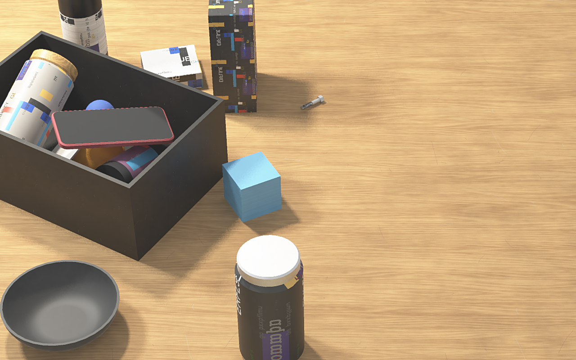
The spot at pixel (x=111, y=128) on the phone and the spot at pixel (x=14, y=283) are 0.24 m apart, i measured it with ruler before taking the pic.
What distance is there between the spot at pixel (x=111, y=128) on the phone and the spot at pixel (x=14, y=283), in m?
0.24 m
